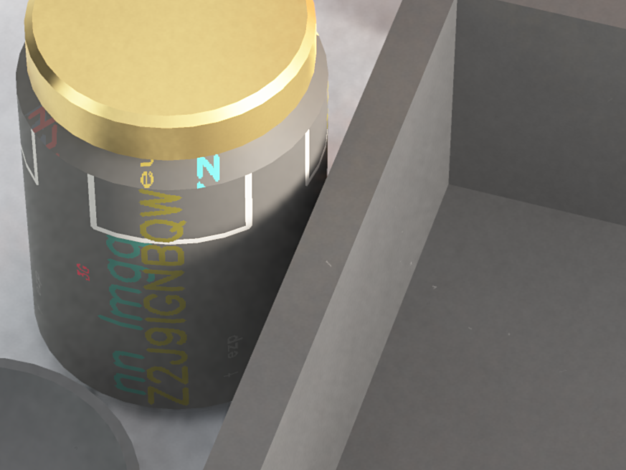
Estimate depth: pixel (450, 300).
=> 37.2 in.
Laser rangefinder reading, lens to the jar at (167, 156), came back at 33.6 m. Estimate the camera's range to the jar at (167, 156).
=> Roughly 33.6 in. The 33.6 m figure must have the wrong number or unit.
